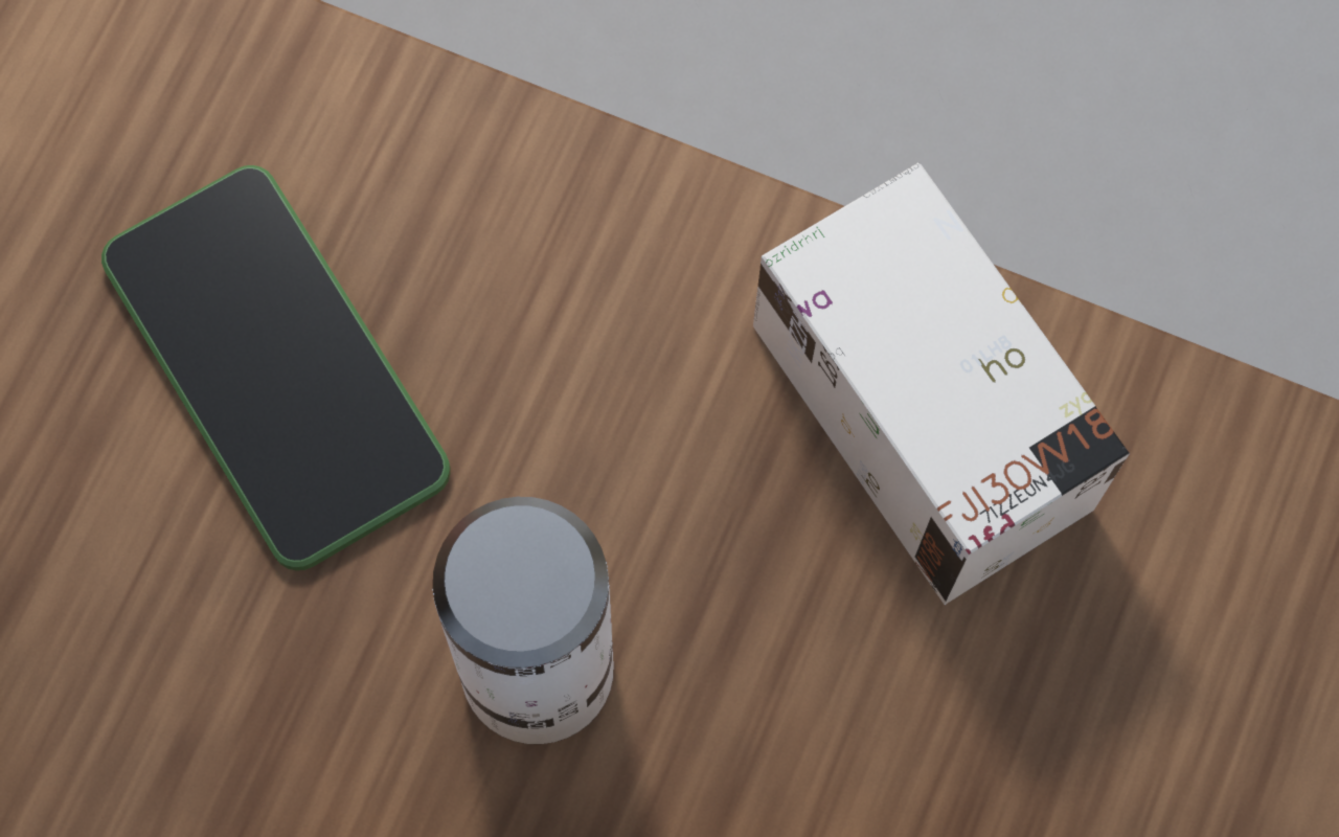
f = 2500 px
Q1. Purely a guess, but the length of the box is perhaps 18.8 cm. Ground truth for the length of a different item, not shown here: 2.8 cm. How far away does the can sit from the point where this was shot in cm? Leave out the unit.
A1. 74.7

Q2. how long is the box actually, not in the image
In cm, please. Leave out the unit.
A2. 13.7

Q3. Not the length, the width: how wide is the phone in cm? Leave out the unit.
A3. 7

